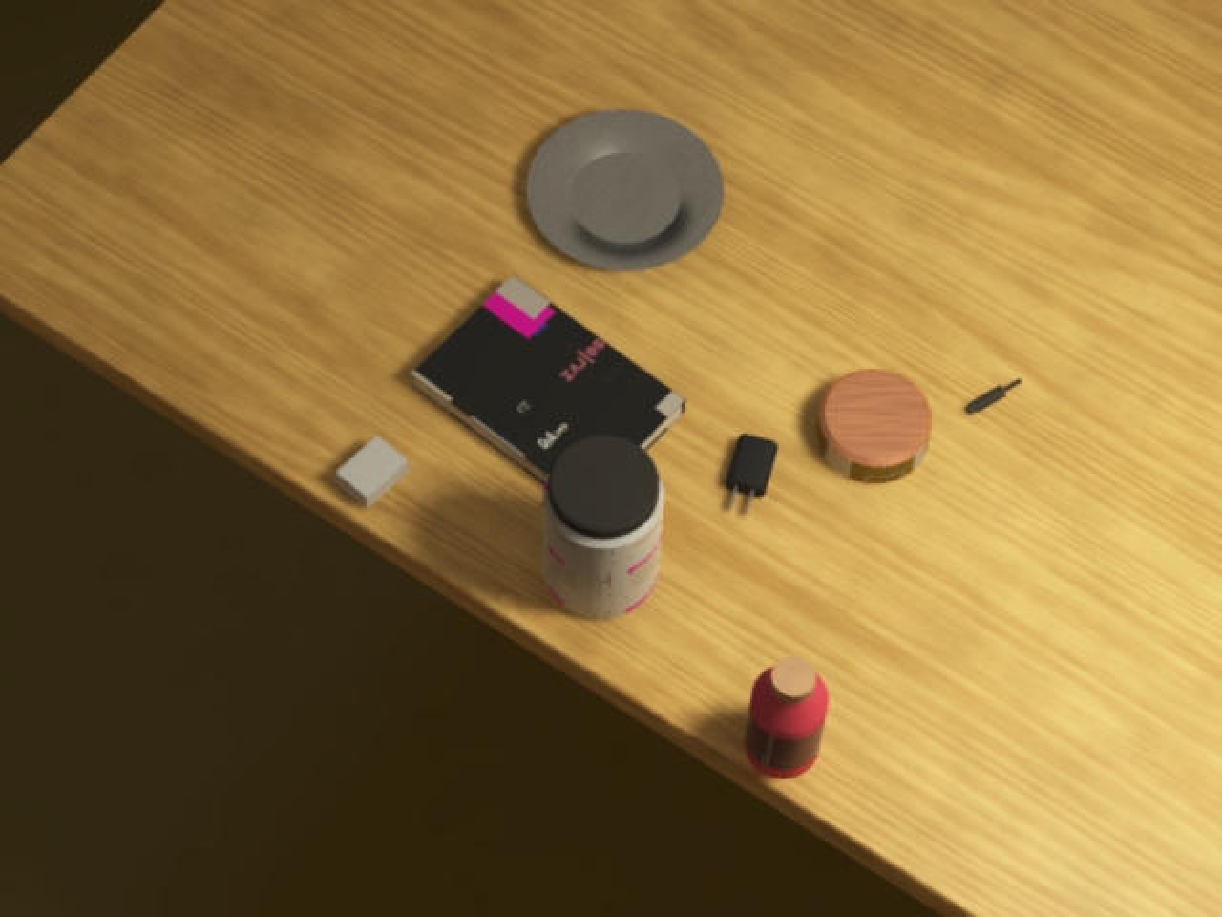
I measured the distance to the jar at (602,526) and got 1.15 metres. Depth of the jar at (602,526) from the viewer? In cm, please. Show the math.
Depth = 115.0 cm (given)
No estimate is needed, so the answer is 115.0 cm.
